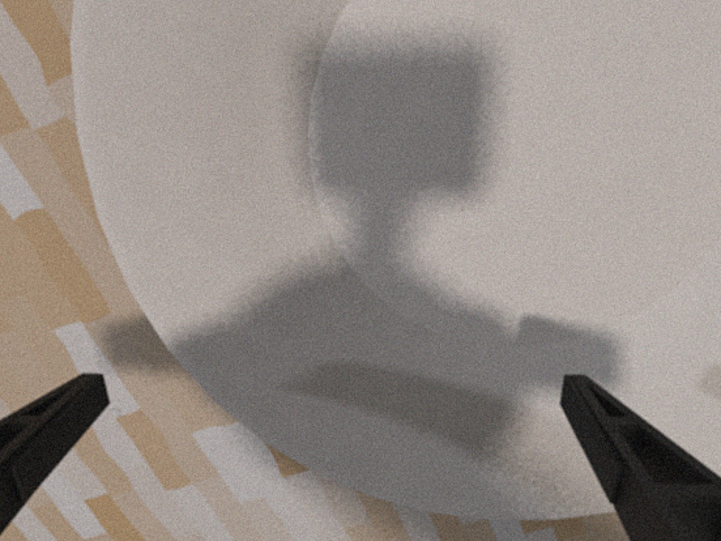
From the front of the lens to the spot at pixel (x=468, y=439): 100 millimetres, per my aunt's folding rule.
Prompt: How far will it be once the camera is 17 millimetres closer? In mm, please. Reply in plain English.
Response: That comes to 83 millimetres.

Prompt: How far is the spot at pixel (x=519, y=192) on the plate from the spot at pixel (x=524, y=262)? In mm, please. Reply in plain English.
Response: The segment joining the spot at pixel (x=519, y=192) on the plate and the spot at pixel (x=524, y=262) has a length of 14 millimetres.

